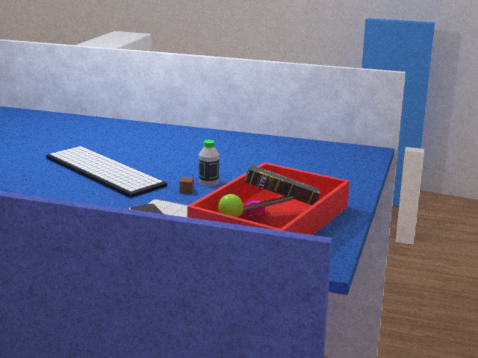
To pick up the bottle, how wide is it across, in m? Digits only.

0.06

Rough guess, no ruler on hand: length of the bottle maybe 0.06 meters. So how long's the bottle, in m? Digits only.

0.13

